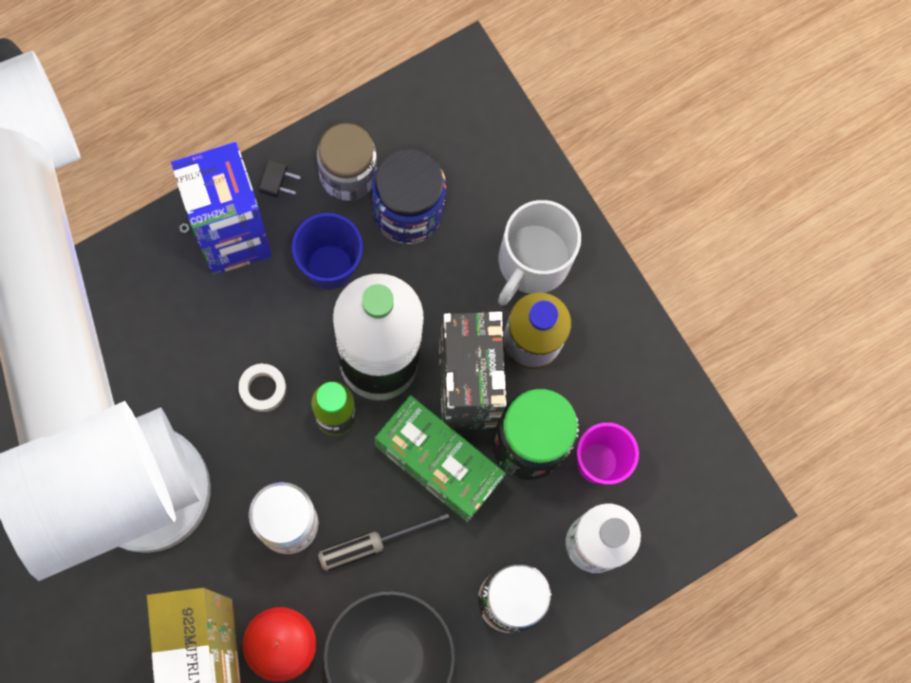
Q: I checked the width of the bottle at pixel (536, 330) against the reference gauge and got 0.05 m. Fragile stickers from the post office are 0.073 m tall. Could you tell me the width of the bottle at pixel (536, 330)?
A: 0.05 m
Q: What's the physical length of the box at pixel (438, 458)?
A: 0.11 m
